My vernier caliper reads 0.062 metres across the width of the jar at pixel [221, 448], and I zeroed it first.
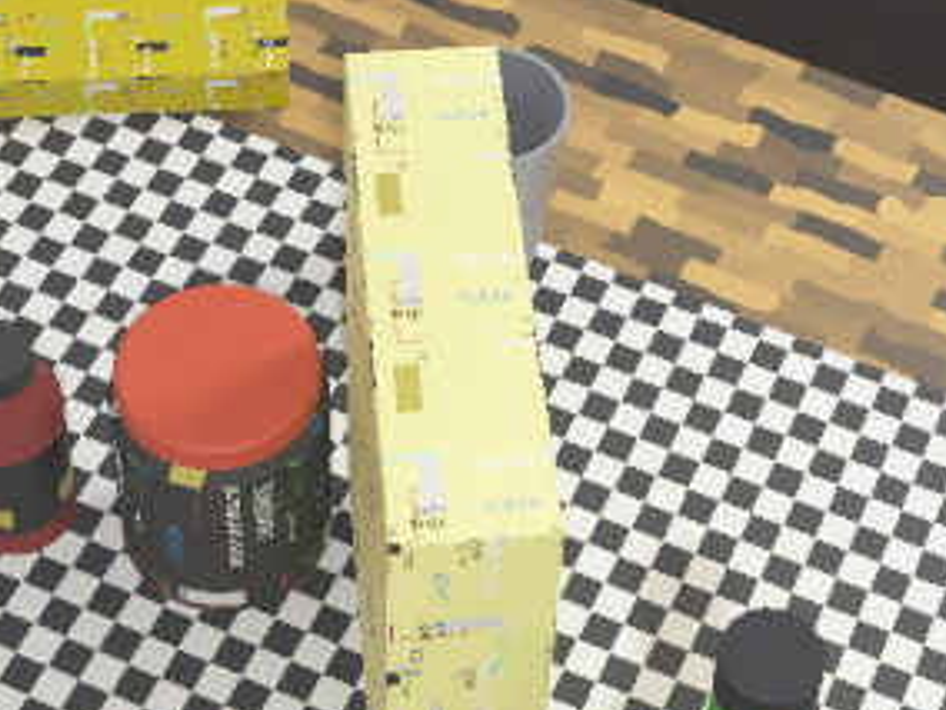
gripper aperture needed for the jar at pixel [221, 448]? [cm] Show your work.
Real size ≈ 6.2 cm (as stated)
There's nothing to calculate: the width is 6.2 cm.
